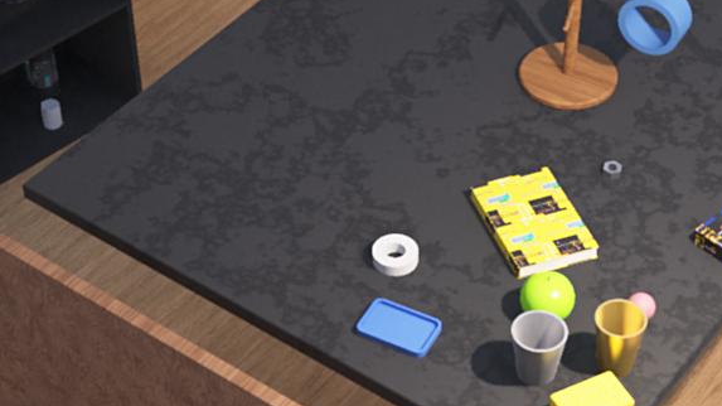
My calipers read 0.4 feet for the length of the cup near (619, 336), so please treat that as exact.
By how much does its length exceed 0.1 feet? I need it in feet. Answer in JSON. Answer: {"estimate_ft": 0.3}
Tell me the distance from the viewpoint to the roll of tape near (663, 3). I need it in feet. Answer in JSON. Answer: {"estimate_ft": 10.2}
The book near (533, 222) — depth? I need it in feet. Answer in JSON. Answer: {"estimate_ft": 10.1}
